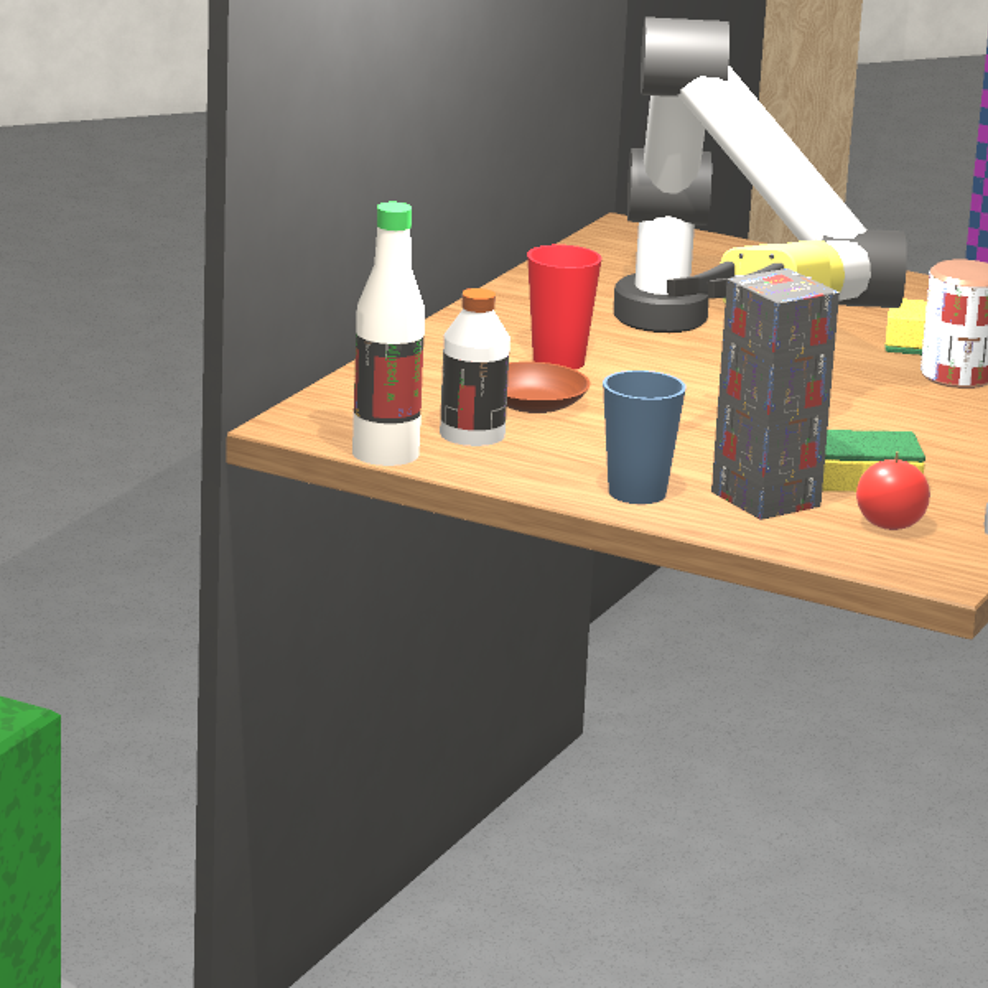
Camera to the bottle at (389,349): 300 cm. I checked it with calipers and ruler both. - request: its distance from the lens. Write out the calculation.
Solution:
Distance from the camera = 300.0 cm (your figure)
Answer: 300.0 cm
